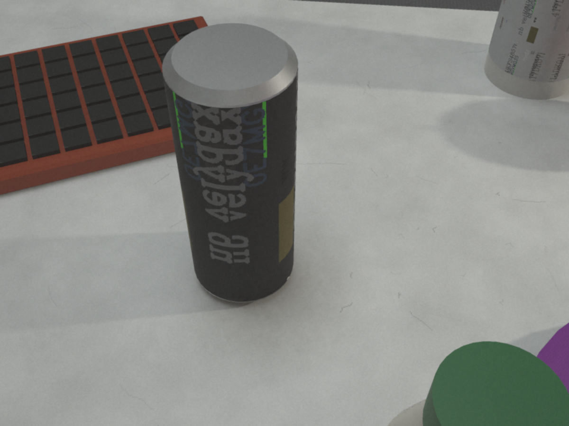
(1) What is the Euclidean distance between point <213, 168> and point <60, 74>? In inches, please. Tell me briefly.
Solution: Somewhere around 9 inches.
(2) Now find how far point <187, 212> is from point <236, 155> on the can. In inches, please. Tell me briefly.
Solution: Roughly 2.2 inches in a straight line.
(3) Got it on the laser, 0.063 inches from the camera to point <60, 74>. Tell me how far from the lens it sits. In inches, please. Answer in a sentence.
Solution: That 0.063 inches doesn't fit this picture. I'd estimate 17.2 inches.
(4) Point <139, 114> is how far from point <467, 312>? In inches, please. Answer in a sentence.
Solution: The distance is about 9.1 inches.
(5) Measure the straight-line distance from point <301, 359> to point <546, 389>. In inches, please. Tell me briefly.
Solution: Roughly 7.1 inches in a straight line.
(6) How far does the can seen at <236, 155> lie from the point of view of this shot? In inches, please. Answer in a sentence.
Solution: Its depth is about 10 inches.
